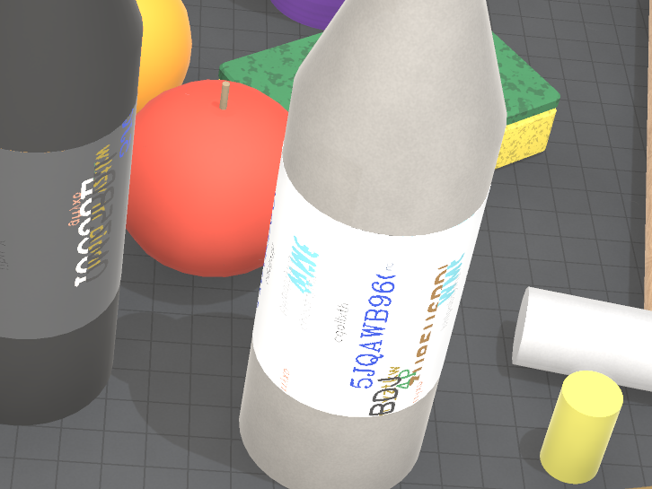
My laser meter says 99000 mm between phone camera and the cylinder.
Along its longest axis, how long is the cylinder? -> Looks like 38 mm.
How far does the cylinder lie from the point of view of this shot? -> Roughly 591 mm. The 99000 mm figure must have the wrong number or unit.
